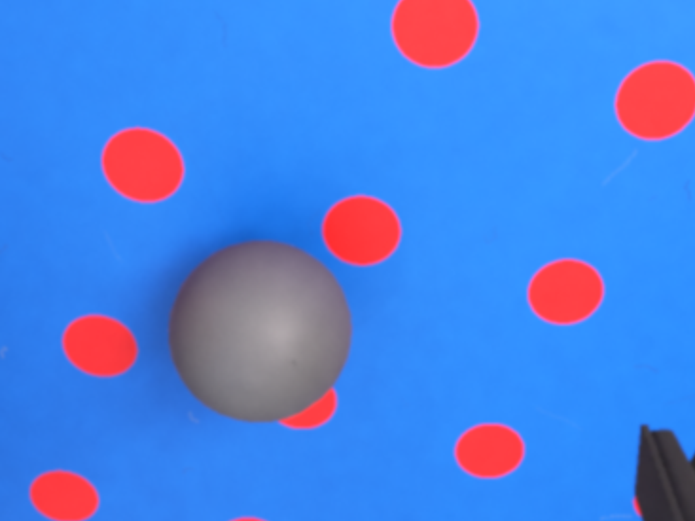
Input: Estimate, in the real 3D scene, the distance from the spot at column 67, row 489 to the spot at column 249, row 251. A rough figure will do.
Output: 4 inches.
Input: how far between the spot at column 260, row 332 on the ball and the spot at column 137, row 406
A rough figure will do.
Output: 3 inches.
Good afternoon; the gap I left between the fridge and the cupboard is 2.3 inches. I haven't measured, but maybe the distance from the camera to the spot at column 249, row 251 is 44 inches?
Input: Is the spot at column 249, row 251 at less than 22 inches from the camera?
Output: Yes.
